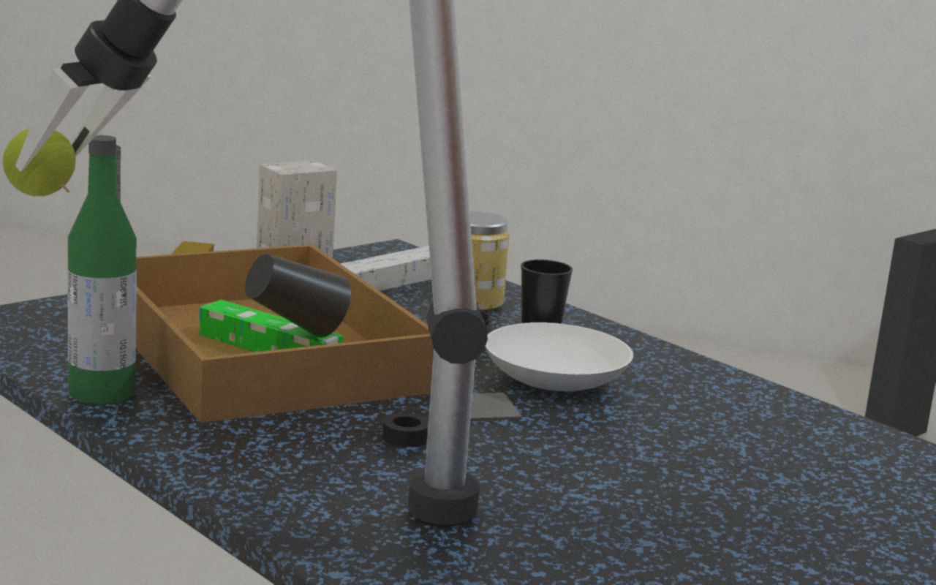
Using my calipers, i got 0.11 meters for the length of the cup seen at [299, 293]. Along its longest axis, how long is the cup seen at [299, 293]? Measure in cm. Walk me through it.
Physical span = 11.0 cm (your figure)
There's nothing to calculate: the length is 11.0 cm.
